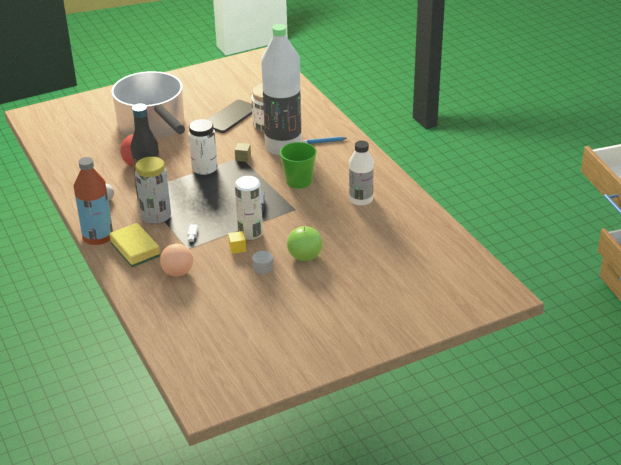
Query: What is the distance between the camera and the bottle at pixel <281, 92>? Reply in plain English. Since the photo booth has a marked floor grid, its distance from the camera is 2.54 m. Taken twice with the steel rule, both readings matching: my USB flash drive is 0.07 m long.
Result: The distance from the camera to the bottle at pixel <281, 92> is 2.54 m.
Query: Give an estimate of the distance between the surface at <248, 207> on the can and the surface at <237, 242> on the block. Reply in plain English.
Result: Measured in 3D, the distance from the surface at <248, 207> on the can to the surface at <237, 242> on the block is 0.08 m.
